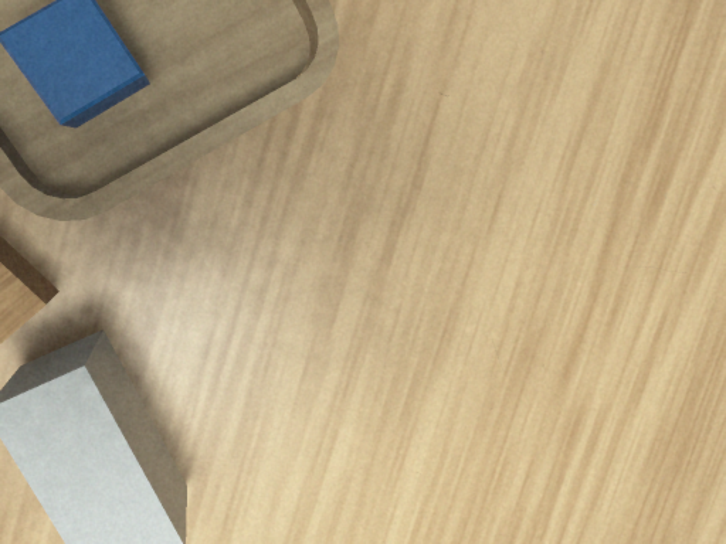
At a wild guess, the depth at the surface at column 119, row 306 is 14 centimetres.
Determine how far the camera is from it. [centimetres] It's 21.9 centimetres away.
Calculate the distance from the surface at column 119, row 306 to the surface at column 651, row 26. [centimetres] About 22.7 centimetres.
